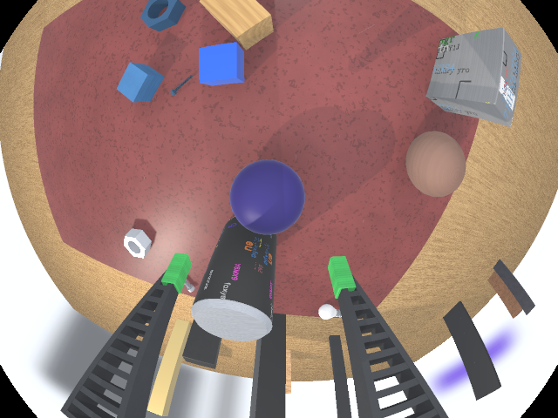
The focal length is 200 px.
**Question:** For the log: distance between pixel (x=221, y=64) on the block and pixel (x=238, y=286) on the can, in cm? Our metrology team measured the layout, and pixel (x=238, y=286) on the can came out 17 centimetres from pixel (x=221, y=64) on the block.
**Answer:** 17

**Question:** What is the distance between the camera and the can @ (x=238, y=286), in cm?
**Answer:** 13.4

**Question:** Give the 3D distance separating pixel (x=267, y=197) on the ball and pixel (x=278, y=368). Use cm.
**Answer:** 149.1

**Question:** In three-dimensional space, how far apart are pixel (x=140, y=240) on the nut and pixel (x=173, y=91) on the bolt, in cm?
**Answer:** 20.3

